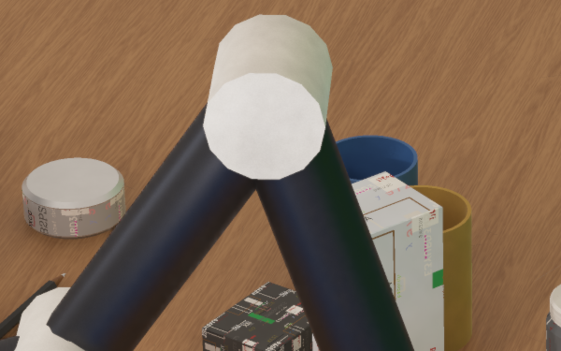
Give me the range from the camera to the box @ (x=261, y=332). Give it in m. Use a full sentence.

Relative to the camera, the box @ (x=261, y=332) sits at a depth of 2.69 m.

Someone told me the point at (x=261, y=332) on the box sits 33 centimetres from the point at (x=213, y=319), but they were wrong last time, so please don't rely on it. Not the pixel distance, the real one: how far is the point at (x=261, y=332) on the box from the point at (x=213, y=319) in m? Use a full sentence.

Between the point at (x=261, y=332) on the box and the point at (x=213, y=319), the distance is 0.04 m.

